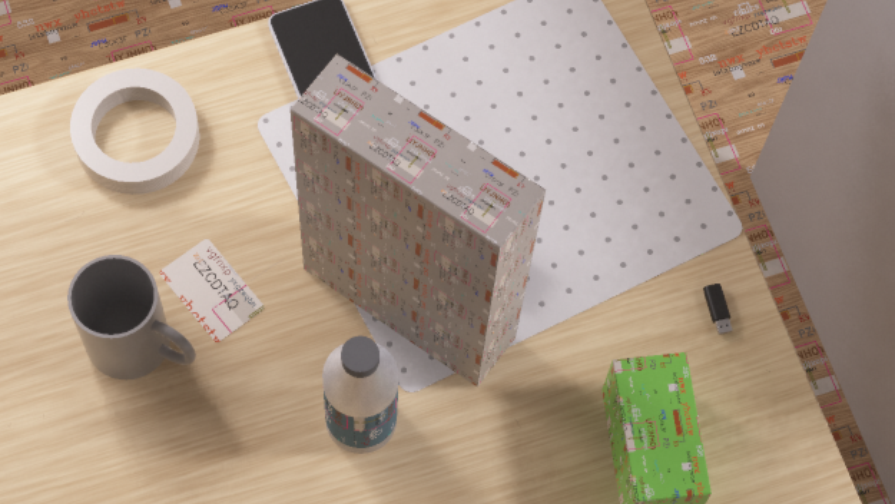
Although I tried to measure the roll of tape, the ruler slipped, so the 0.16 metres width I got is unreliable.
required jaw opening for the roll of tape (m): 0.11
